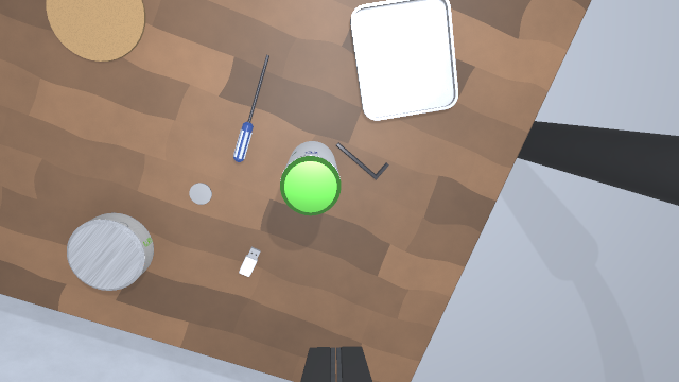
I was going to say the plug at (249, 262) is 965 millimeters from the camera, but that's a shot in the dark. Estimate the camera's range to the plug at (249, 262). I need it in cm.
49.8
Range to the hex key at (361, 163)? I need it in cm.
48.3
